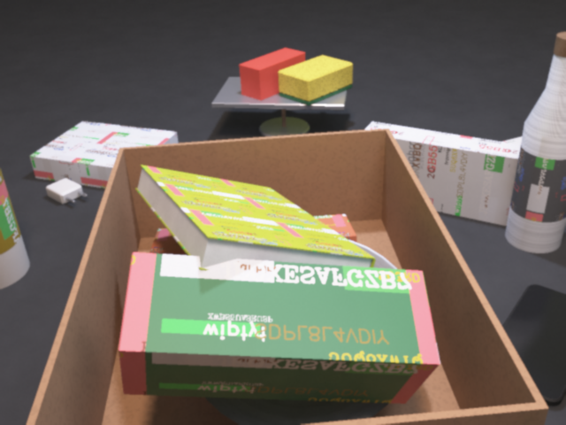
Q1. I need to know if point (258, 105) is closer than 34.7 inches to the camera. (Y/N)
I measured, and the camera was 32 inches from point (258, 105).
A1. Y

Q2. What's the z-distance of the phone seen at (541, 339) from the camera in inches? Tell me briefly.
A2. The range from the camera to the phone seen at (541, 339) is 19.5 inches.

